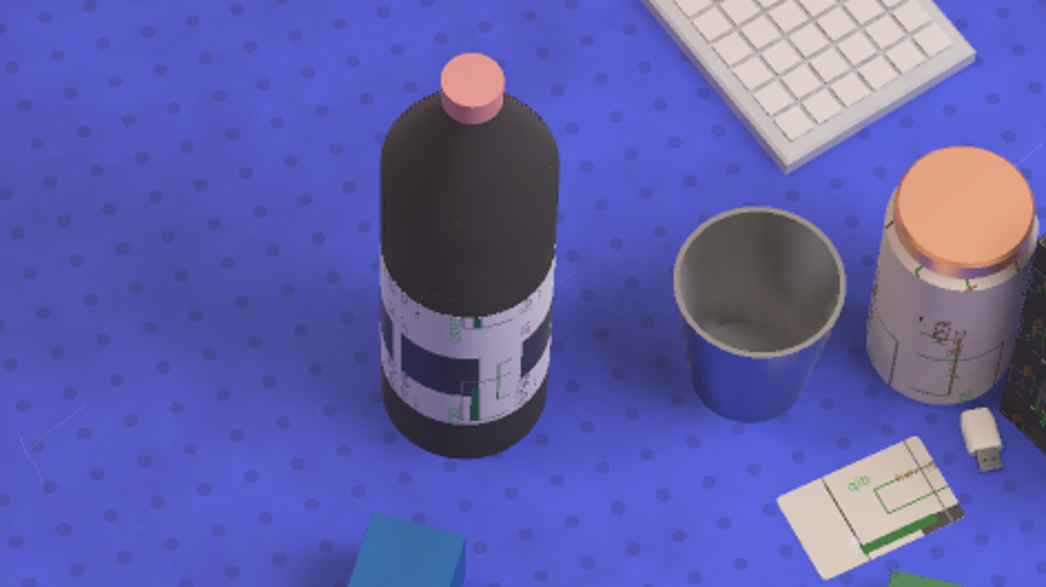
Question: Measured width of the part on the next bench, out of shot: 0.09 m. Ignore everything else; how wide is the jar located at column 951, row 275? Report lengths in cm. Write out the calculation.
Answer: Depth ≈ 266.8 cm
Edge pixels: (879, 260), (1024, 289)
Size in pixels = √((1024 - 879)² + (289 - 260)²) = 148 px
Focal length ≈ 5190 px
True size = depth × size in pixels / focal length = 266.8 × 148 / 5190 = 7.6 cm
